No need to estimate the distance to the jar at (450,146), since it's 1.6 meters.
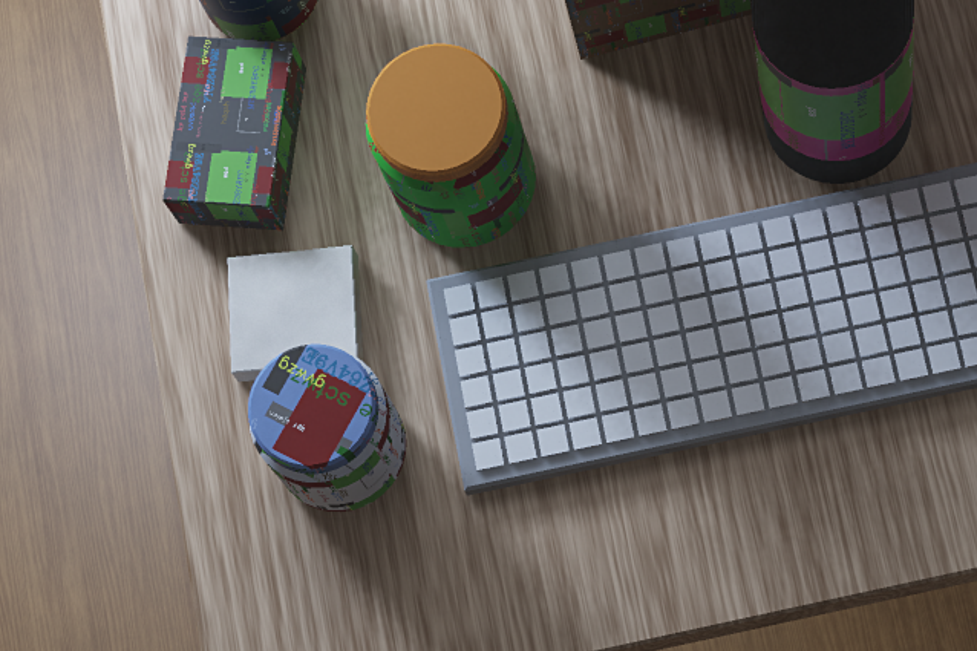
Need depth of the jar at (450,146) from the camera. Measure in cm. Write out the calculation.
Depth = 160.0 cm (given)
No estimate is needed, so the answer is 160.0 cm.
